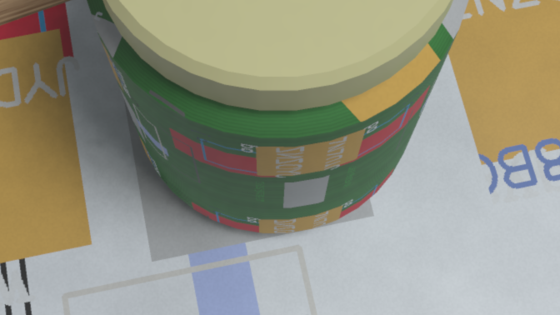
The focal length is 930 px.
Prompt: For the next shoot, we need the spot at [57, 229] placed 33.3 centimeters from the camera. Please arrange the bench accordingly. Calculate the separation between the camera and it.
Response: 28.4 centimeters

